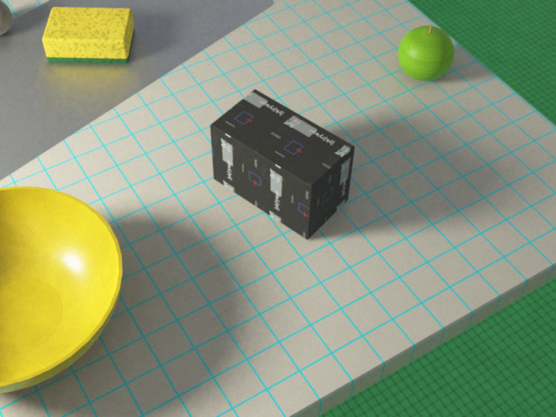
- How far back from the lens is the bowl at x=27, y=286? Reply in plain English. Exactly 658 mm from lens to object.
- 658 mm.
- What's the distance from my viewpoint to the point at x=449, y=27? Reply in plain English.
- The depth is 2100 mm.
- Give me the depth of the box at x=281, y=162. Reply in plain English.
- 659 mm from the camera.
